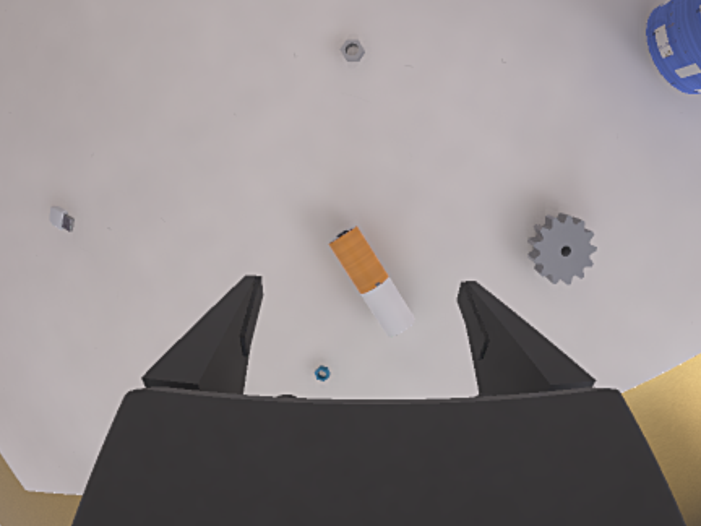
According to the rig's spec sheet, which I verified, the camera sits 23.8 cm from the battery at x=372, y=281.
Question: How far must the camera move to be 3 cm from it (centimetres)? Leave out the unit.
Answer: 20.8

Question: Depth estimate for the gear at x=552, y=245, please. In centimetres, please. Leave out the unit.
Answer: 21.9

